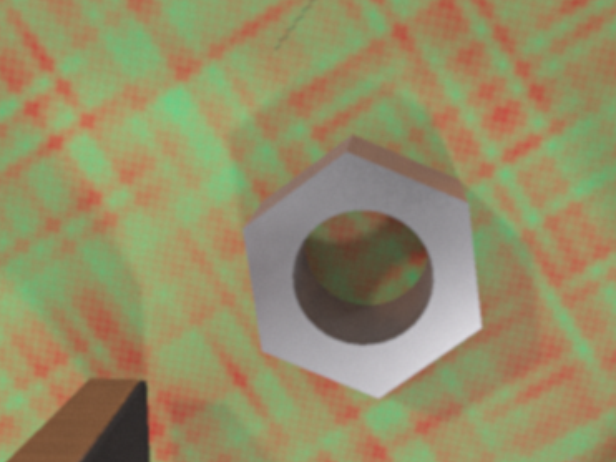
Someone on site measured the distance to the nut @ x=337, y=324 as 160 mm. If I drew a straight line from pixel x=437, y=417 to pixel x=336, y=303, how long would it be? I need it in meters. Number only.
0.034

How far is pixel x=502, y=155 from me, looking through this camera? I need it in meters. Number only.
0.162

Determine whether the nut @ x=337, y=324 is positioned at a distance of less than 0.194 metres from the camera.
Yes

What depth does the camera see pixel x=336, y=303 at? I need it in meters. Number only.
0.17

